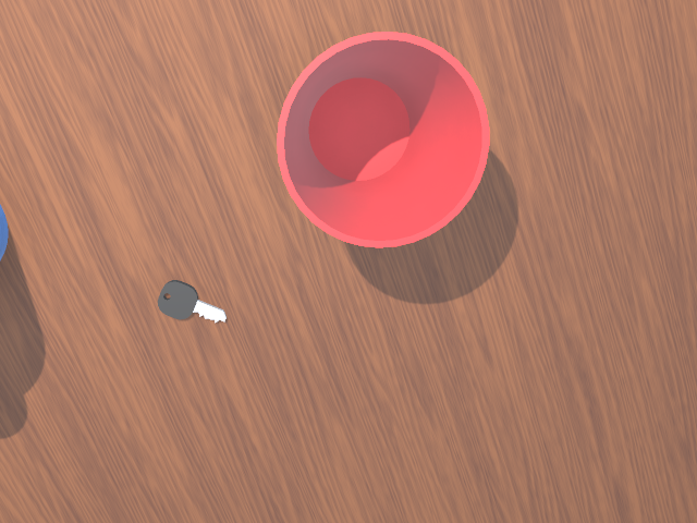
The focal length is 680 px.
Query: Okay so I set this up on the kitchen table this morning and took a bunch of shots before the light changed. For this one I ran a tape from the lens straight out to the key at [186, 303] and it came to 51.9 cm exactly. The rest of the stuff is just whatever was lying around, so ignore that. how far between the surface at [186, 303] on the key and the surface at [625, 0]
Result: 39 cm
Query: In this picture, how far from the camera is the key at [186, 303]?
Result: 51.9 cm
